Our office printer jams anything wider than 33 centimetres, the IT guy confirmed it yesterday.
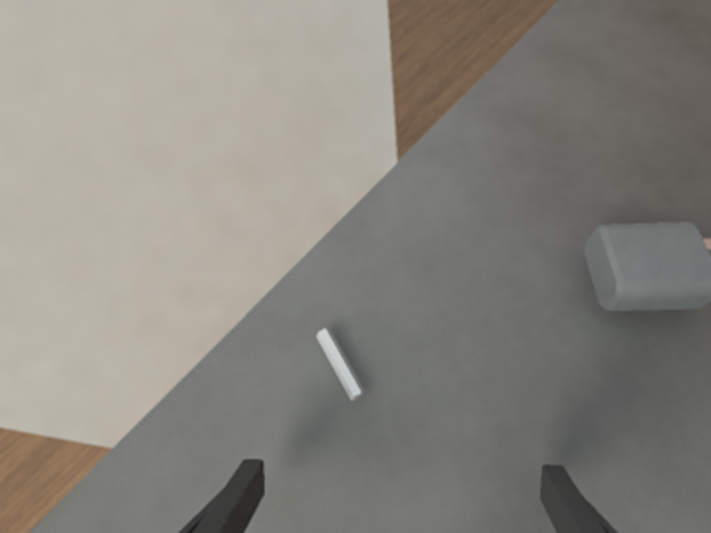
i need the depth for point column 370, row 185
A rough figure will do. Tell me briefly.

That's 92 centimetres.

